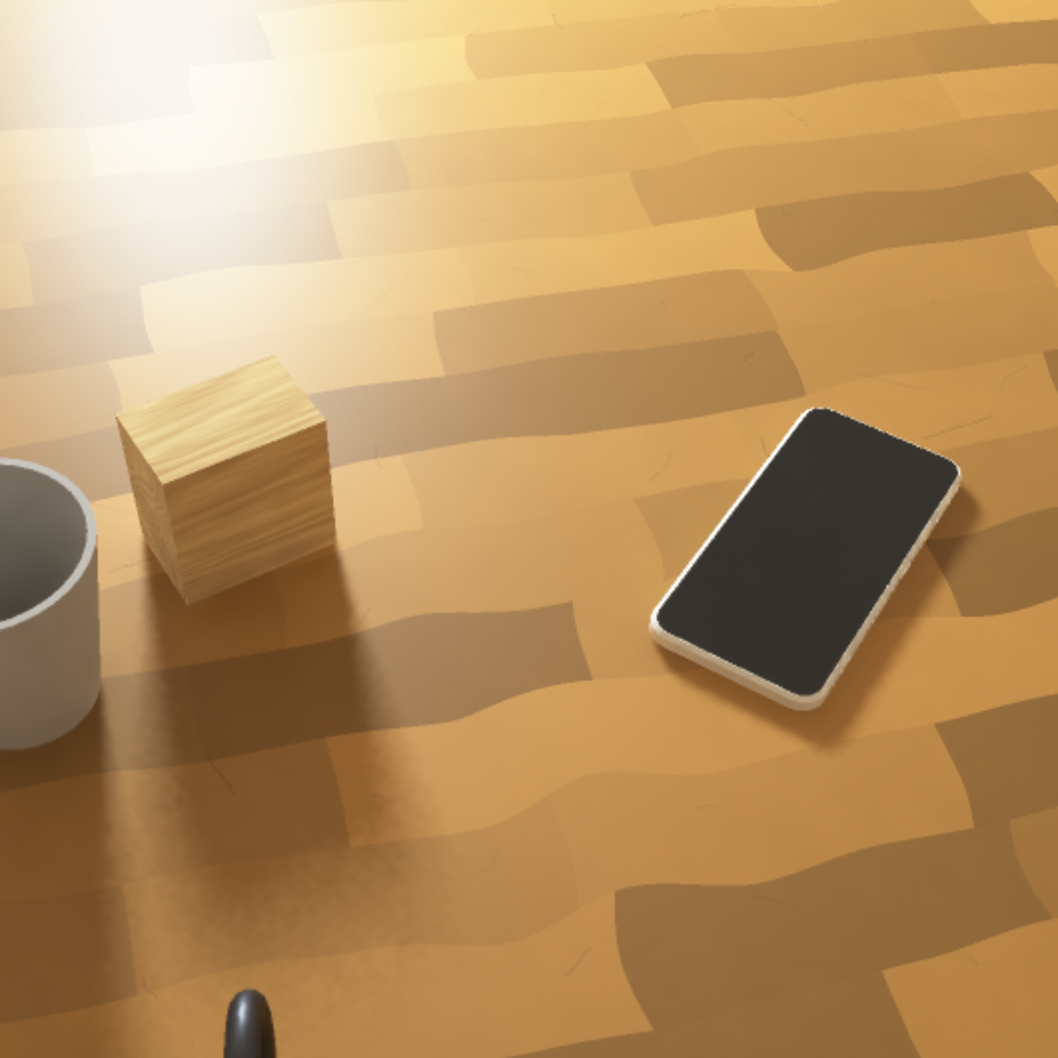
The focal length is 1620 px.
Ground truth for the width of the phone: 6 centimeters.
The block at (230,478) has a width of 6 centimeters.
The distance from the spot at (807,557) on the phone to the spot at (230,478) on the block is 19 centimeters.
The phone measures 6 centimeters across.
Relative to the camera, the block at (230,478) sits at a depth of 48 centimeters.
